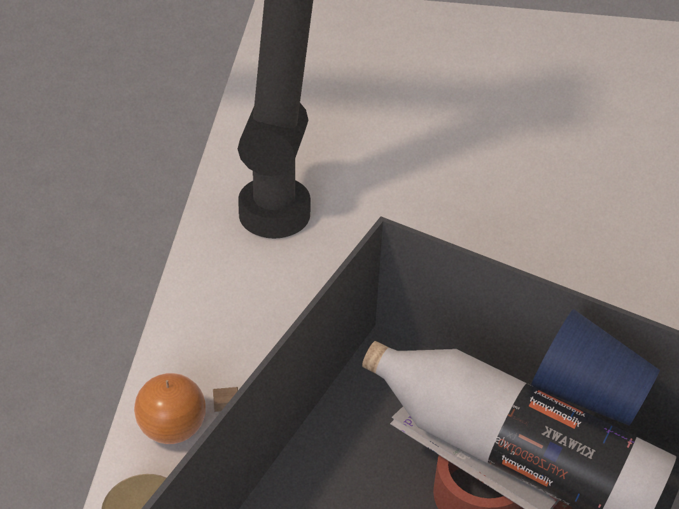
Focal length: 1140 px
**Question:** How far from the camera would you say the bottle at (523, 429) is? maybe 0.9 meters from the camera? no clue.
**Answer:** 1.078 meters

